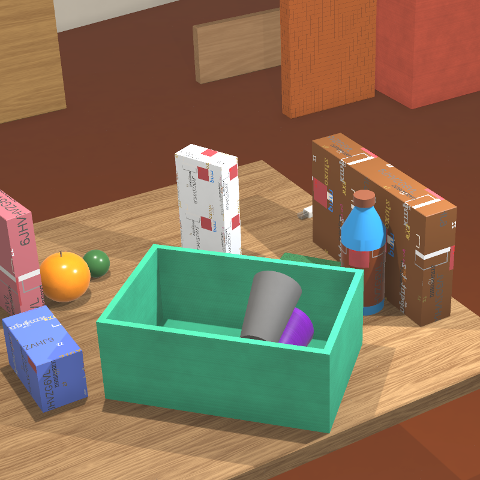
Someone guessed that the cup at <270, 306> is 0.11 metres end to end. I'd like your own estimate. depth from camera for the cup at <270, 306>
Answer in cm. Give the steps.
True span ≈ 9.3 cm
Edges: (264, 340), (280, 273)
Apparent span = sqrt((280 - 264)^2 + (340 - 273)^2) = 69 px
Focal length ≈ 1140 px
Depth = focal length * true span / apparent span = 1140 * 9.3 / 69 = 153.7 cm
